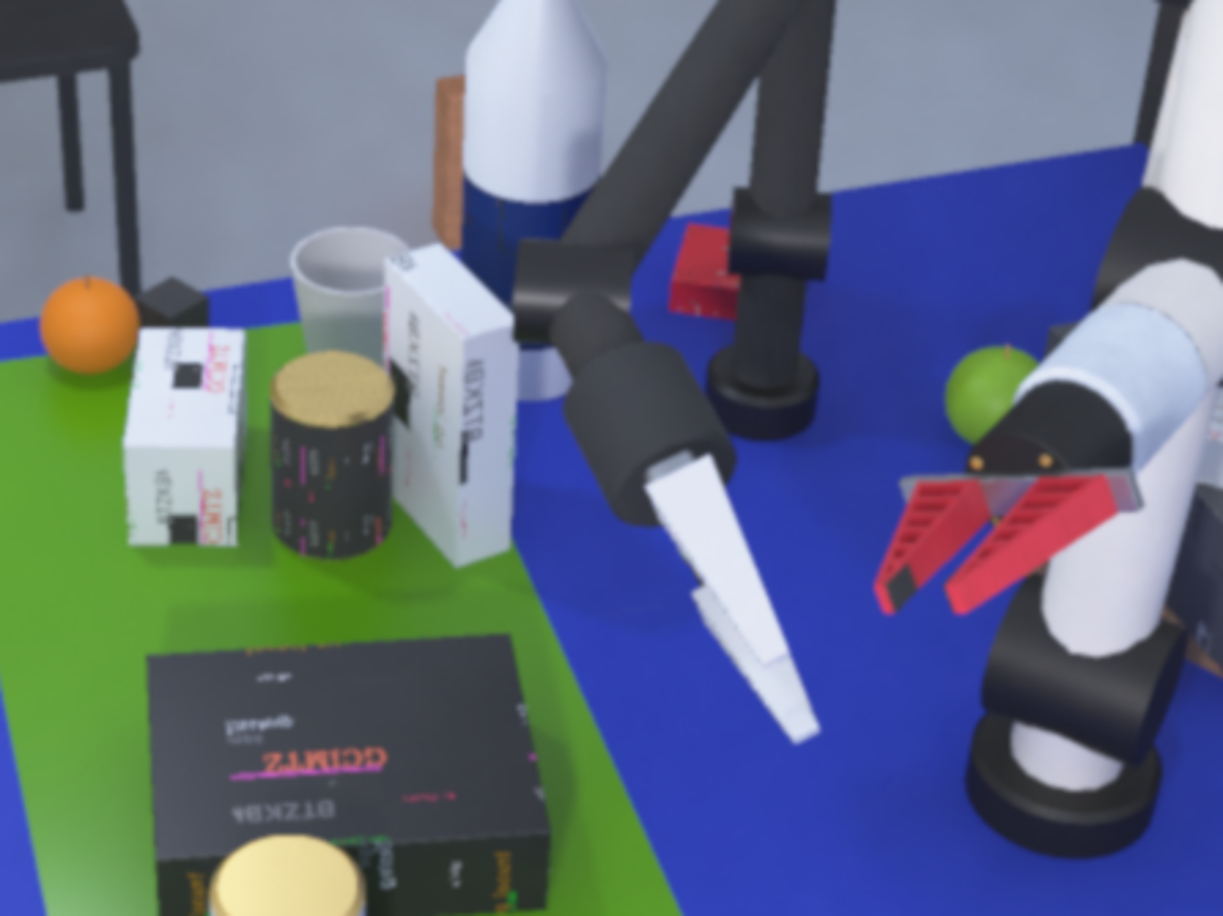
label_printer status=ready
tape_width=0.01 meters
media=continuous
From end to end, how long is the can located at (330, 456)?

0.13 meters

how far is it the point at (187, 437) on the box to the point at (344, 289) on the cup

0.23 meters

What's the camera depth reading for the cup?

1.86 meters

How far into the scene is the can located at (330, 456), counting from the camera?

1.64 meters

